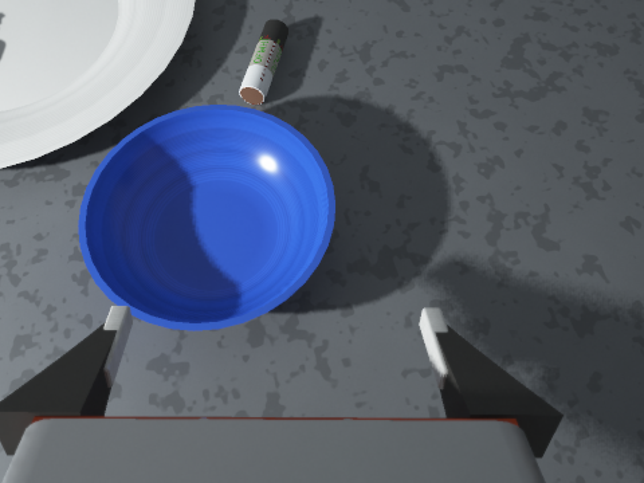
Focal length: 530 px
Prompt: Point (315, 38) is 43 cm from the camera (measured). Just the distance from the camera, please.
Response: That's 43 cm.

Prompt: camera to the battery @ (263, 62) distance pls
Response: That's 39.3 cm.

